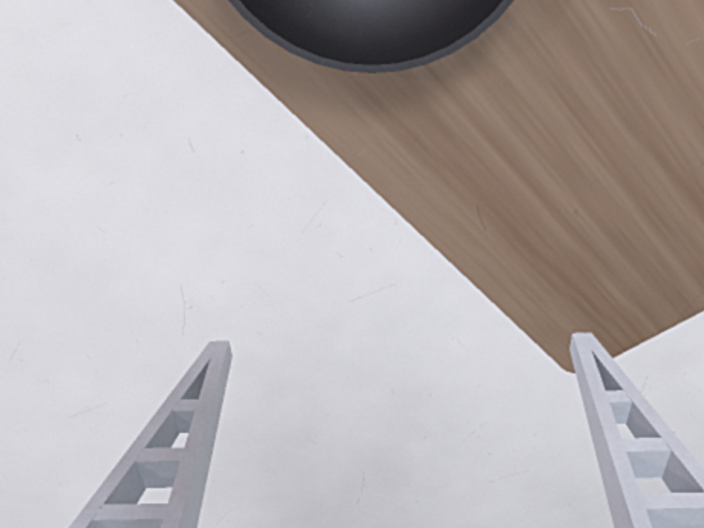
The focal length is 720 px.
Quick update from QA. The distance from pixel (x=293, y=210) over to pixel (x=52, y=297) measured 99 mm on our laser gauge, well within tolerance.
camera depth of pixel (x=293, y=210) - 248 mm
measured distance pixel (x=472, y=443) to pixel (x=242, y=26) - 214 mm
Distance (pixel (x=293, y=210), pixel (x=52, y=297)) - 99 mm
